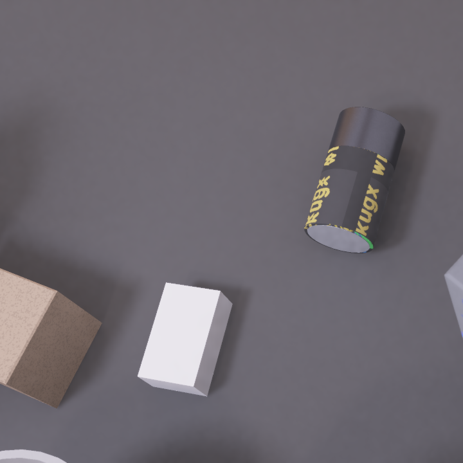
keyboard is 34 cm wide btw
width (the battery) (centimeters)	3
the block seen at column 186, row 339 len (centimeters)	5
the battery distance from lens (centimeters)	44
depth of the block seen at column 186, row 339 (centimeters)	43
